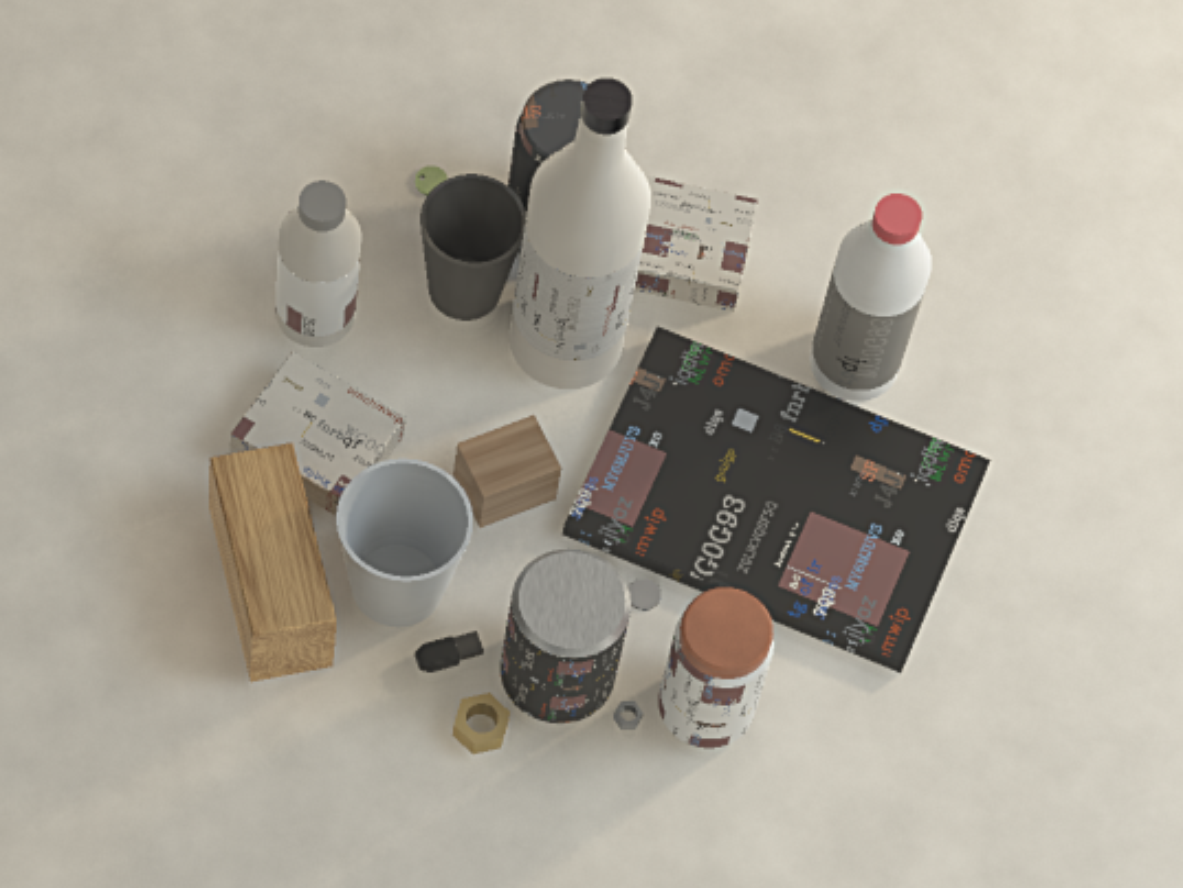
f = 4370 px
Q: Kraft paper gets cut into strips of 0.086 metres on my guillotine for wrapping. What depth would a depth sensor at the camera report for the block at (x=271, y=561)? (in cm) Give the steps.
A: Physical size ~ 14.3 cm
Opposite edges: (246, 451), (298, 672)
Apparent size = sqrt((298 - 246)**2 + (672 - 451)**2) = 227 px
Distance from the camera = focal length * physical size / apparent size = 4370 * 14.3 / 227 = 275.3 cm
